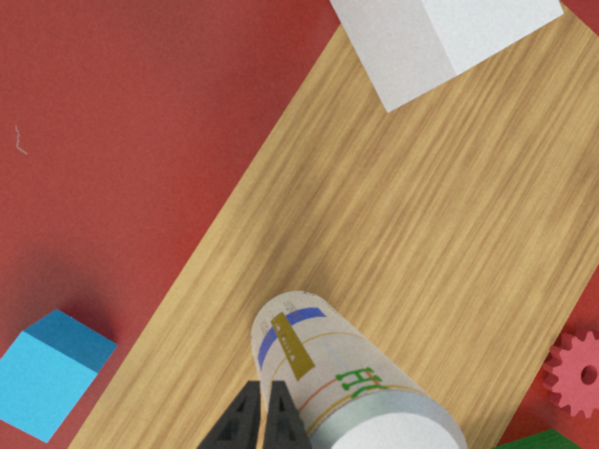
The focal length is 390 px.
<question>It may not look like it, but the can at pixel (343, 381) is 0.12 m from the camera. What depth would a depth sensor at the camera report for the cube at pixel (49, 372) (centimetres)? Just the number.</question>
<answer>18.2</answer>
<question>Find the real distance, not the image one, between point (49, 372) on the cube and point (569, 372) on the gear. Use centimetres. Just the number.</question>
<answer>32.7</answer>
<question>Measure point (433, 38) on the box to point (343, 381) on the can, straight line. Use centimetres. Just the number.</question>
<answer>15.2</answer>
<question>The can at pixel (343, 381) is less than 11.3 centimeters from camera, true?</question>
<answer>no</answer>
